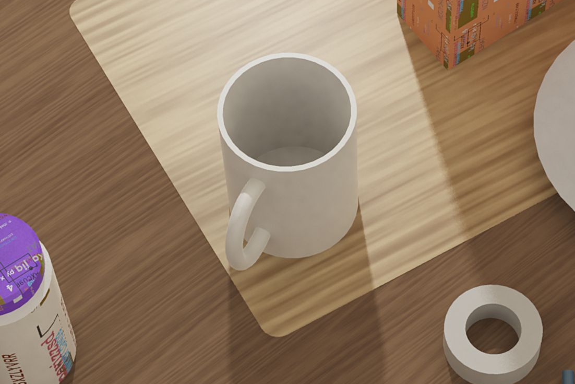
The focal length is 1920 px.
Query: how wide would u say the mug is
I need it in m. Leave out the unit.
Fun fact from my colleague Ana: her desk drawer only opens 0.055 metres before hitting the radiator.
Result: 0.075
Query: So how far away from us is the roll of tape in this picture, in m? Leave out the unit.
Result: 1.1
